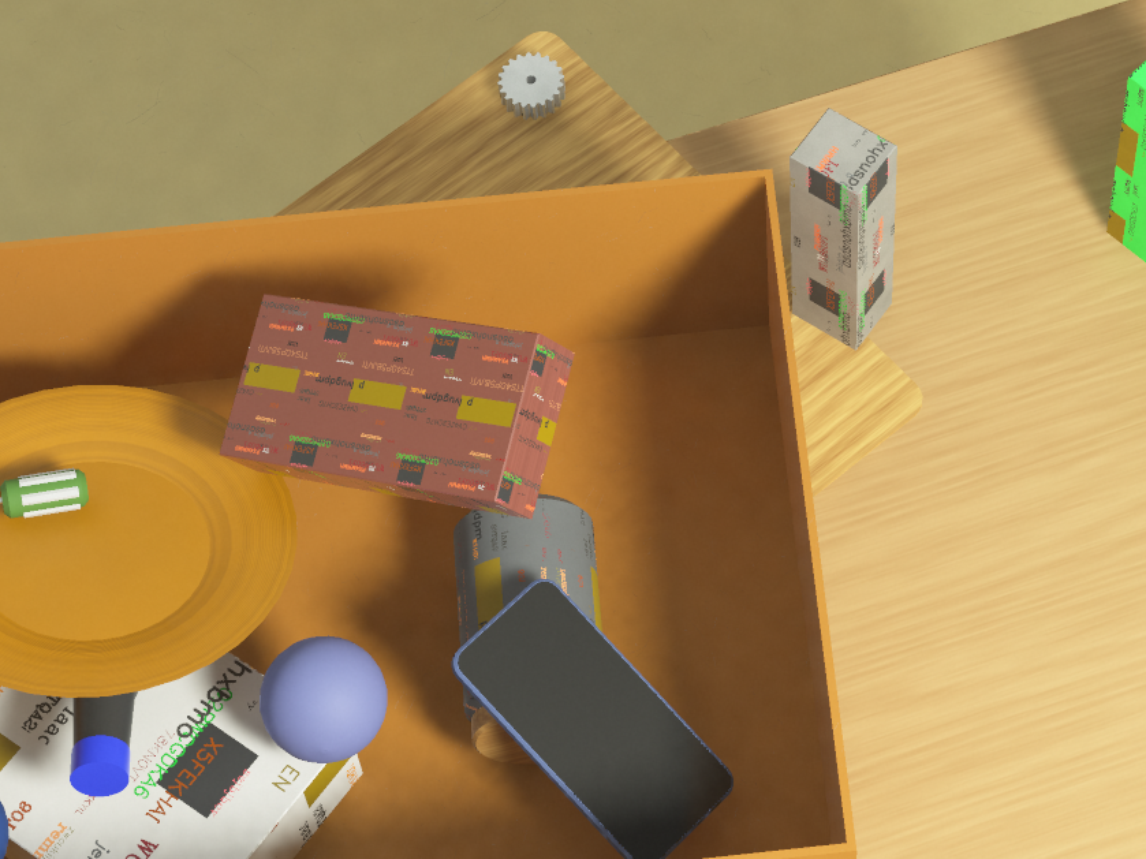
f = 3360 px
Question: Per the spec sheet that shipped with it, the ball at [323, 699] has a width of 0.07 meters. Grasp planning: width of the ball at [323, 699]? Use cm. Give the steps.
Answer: Actual size = 7.0 cm (your figure)
Answer: 7.0 cm
